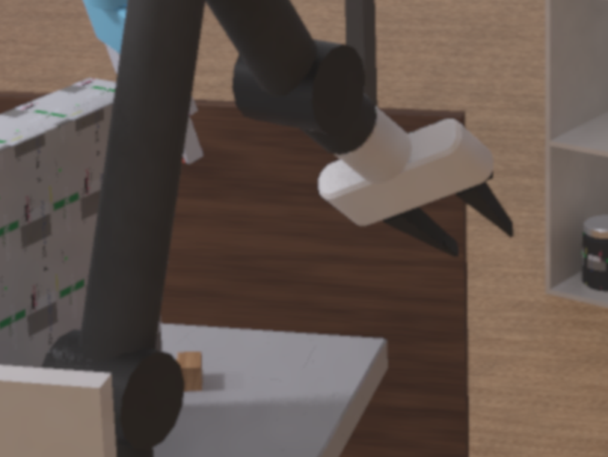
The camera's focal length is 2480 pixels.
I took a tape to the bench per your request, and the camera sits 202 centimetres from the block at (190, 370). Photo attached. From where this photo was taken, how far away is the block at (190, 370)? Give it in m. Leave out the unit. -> 2.02
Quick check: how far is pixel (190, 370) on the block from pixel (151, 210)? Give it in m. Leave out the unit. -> 0.38
